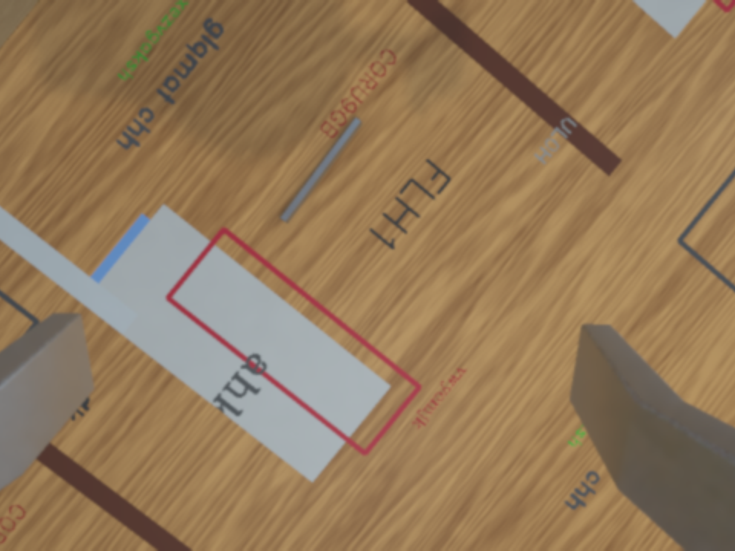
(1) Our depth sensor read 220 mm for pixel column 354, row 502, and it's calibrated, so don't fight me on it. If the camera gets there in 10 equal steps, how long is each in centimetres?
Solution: 2.2cm.
